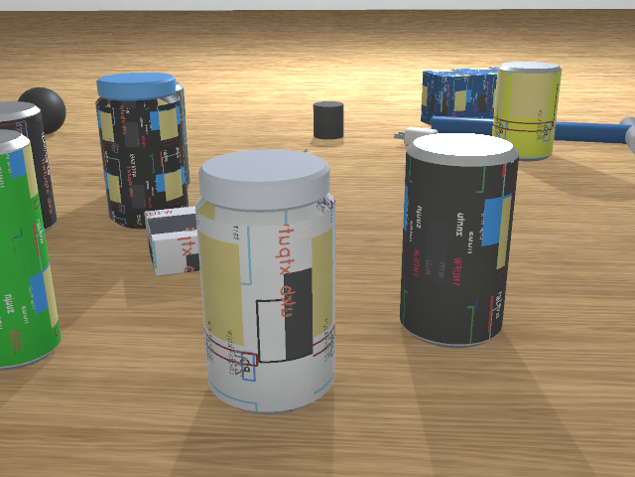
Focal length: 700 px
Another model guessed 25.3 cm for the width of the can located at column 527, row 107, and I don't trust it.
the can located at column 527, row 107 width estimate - 7.1 cm
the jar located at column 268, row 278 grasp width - 6.8 cm
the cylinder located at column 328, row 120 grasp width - 4.1 cm
